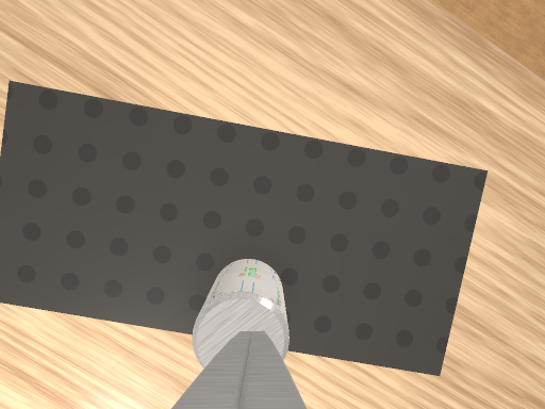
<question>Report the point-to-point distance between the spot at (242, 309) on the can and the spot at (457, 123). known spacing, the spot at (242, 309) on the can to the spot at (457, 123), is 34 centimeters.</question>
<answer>34 centimeters.</answer>
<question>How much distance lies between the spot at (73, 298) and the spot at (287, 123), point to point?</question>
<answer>34.6 centimeters.</answer>
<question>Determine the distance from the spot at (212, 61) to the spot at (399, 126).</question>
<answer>24 centimeters.</answer>
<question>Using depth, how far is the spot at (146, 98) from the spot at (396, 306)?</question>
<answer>40.5 centimeters.</answer>
